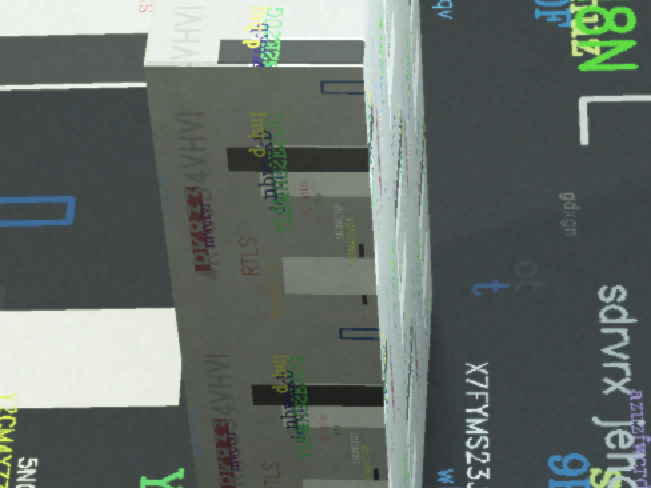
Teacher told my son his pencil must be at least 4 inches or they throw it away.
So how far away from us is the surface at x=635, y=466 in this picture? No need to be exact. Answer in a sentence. The camera is separated from the surface at x=635, y=466 by 41 inches.
